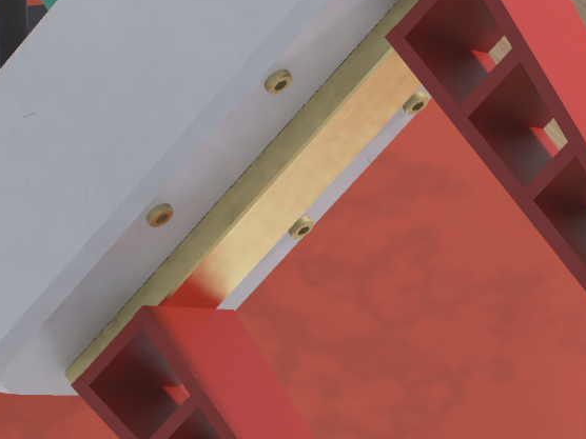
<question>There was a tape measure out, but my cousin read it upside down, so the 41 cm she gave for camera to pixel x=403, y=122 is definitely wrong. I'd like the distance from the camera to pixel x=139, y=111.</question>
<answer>50.3 cm</answer>
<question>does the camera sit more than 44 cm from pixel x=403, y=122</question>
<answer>yep</answer>
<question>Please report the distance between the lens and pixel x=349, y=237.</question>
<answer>92 cm</answer>
